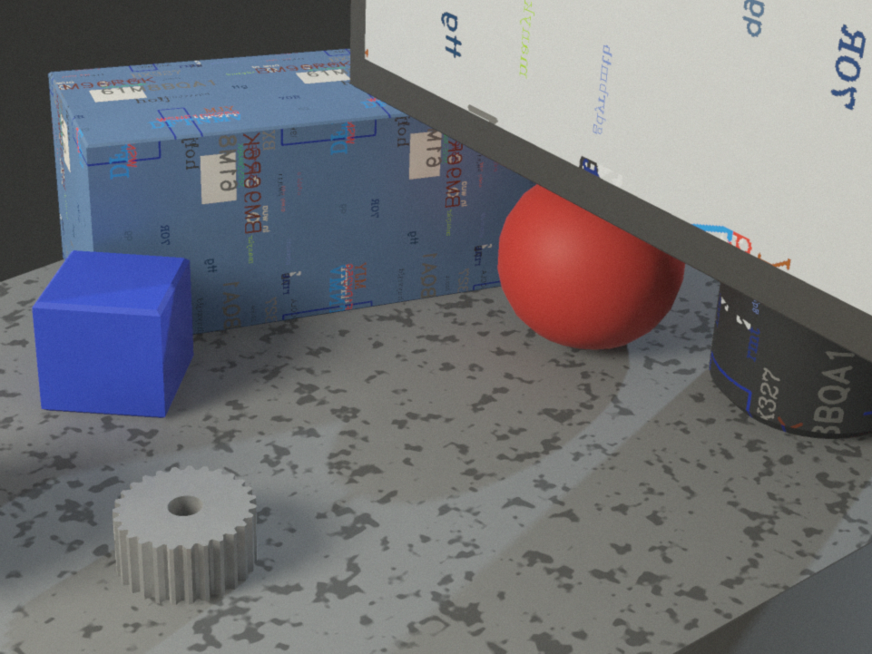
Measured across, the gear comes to 1.4 inches.
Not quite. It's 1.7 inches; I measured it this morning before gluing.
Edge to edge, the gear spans 1.7 inches.
